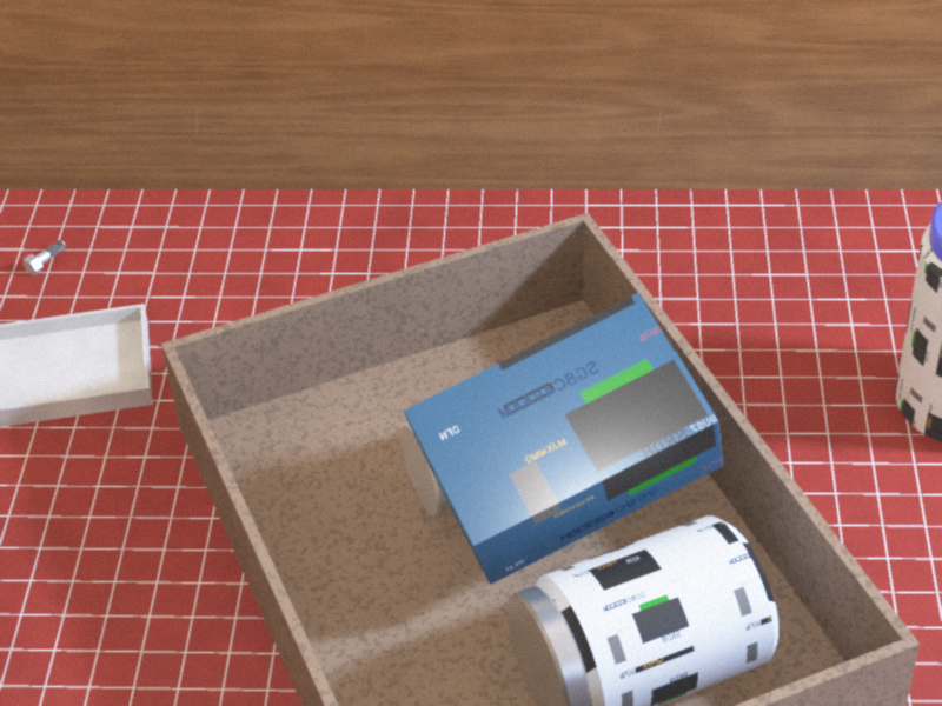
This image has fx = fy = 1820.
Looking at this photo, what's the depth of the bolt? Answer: about 1.319 meters
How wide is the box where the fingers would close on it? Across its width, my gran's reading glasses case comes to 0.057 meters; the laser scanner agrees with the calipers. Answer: about 0.152 meters
